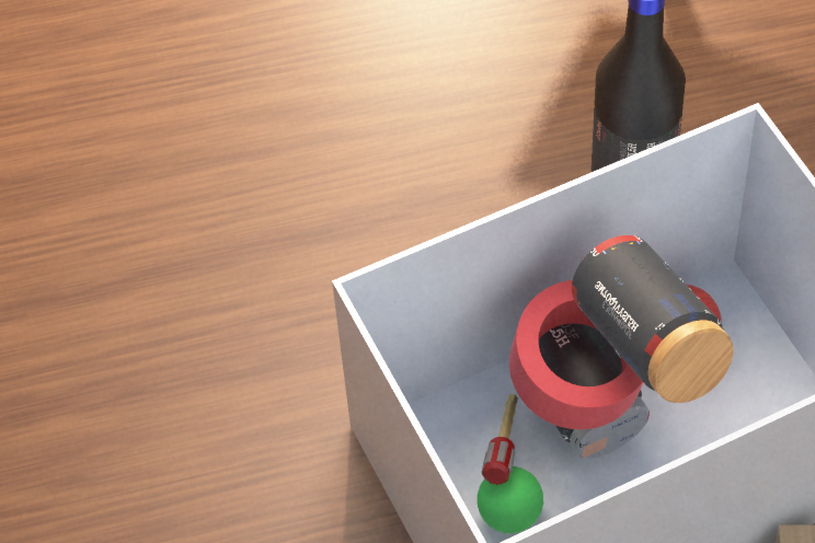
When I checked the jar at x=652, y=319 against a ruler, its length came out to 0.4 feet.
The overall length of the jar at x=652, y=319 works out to 0.4 feet.
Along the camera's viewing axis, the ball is 4.6 feet out.
